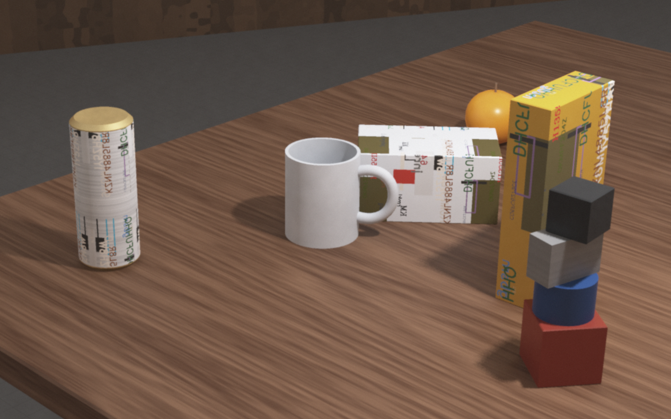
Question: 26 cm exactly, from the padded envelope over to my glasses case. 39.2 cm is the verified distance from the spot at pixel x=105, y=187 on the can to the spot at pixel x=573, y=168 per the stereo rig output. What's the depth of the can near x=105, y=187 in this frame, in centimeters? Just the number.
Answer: 108.4

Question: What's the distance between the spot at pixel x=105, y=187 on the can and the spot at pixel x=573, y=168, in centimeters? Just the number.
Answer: 39.2

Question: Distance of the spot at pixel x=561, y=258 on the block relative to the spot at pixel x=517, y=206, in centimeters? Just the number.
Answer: 12.1

